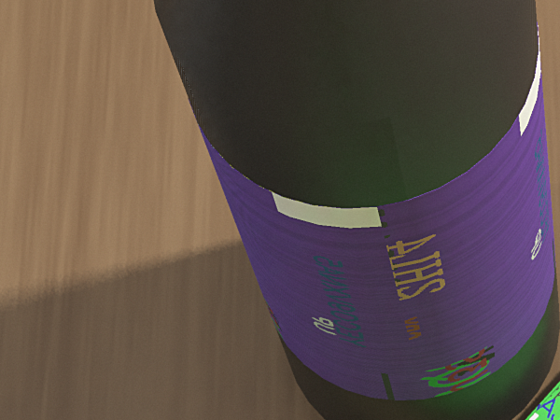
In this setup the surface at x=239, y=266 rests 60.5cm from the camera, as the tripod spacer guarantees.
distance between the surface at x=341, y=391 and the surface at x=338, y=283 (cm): 7.5
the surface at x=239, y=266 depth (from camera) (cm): 60.5
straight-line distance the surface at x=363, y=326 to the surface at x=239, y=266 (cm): 11.3
